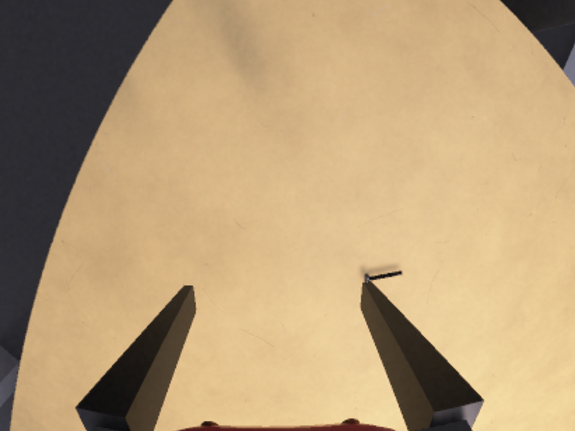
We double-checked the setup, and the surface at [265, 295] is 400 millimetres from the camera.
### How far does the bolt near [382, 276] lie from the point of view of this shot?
Approx. 386 millimetres

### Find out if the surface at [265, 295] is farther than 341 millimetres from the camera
Yes

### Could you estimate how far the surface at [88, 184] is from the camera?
Approx. 358 millimetres

